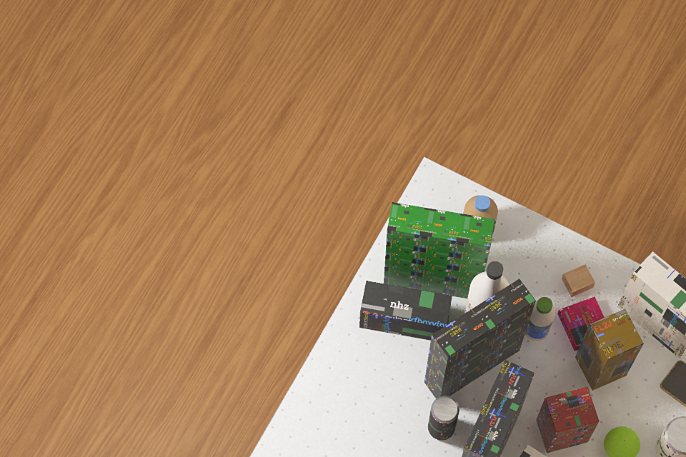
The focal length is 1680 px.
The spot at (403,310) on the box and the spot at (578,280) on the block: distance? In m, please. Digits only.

0.37

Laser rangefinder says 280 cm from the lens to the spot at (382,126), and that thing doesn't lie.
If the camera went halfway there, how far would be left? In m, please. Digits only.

1.4

